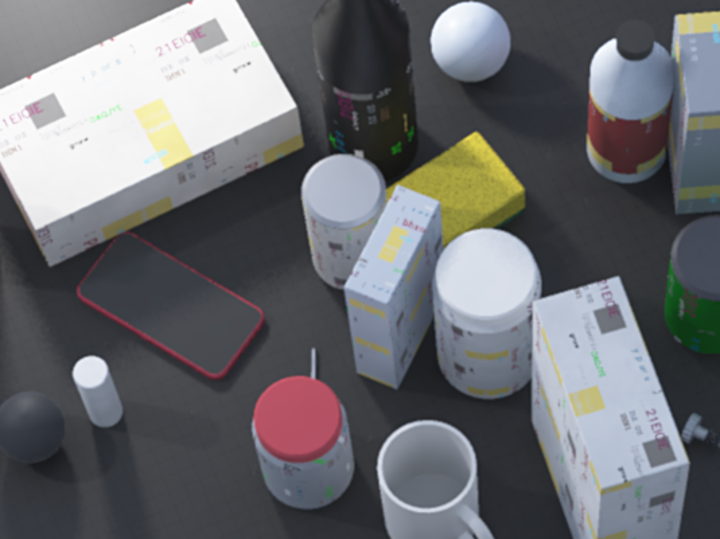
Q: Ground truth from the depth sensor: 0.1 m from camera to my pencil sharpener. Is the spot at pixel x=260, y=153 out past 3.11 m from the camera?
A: Nope
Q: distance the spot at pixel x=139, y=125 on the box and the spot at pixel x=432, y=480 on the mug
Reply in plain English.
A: Approximately 0.38 m.
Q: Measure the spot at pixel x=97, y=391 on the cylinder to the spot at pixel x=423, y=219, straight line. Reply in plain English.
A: They're about 0.29 m apart.
